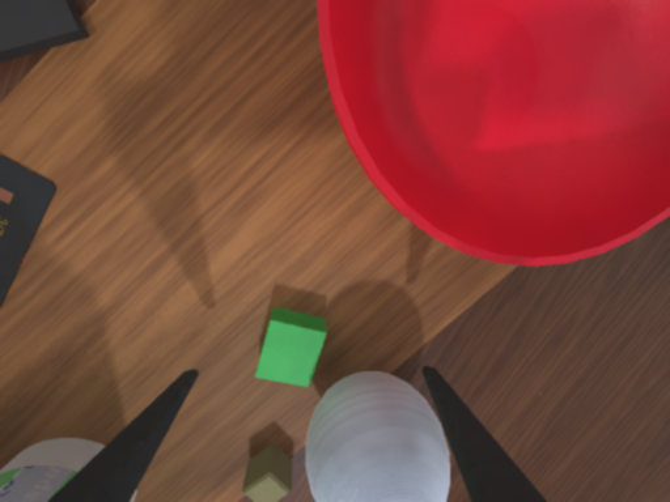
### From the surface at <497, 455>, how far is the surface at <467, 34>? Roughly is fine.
6 inches

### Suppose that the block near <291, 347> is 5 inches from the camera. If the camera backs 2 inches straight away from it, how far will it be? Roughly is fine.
7 inches

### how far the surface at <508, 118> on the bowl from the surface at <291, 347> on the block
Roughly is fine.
6 inches

